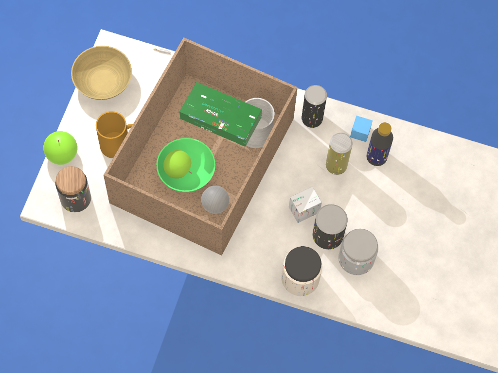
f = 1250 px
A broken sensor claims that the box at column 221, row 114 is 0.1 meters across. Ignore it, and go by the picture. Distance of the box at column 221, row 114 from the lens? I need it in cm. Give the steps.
Physical size ≈ 9.7 cm
Endpoints: (212, 132), (228, 95)
Size in the image = √((228 - 212)² + (132 - 95)²) = 40 px
Depth = focal length × physical size / size in the image = 1250 × 9.7 / 40 = 303.1 cm
